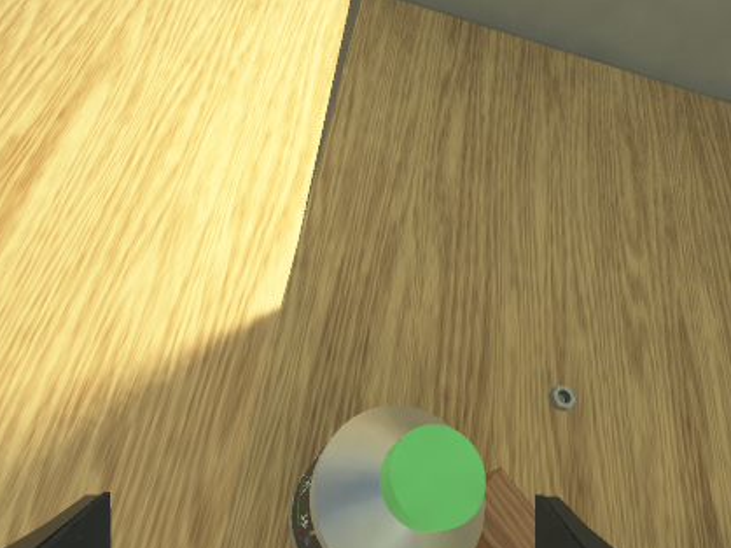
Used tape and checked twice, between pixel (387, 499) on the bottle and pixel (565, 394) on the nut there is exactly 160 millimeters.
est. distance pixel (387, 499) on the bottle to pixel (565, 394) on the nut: 160 millimeters
